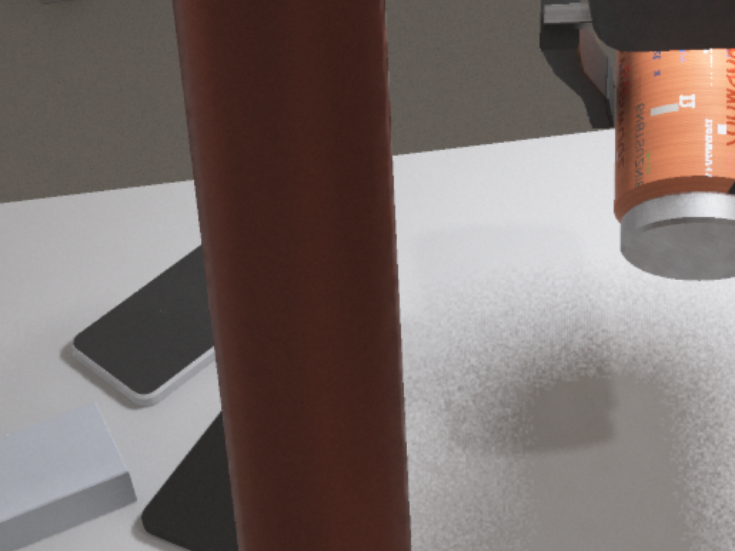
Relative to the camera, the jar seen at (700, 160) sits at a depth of 92.8cm.
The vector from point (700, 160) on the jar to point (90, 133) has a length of 167.4cm.
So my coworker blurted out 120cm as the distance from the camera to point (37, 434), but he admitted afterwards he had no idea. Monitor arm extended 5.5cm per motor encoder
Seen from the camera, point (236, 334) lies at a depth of 71.9cm.
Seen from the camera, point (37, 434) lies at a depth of 111.4cm.
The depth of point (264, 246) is 68.6cm.
